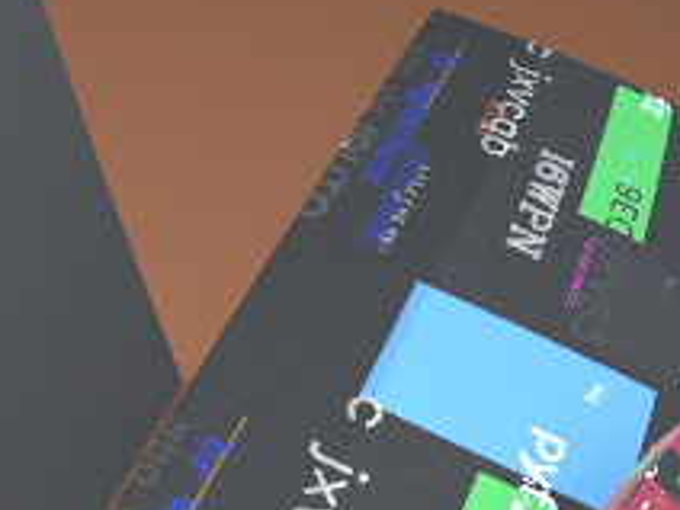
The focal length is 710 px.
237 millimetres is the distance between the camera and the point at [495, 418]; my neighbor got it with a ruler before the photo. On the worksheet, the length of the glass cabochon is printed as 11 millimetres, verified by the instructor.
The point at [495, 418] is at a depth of 237 millimetres.
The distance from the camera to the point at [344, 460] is 226 millimetres.
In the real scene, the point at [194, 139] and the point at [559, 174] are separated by 1225 millimetres, point to point.
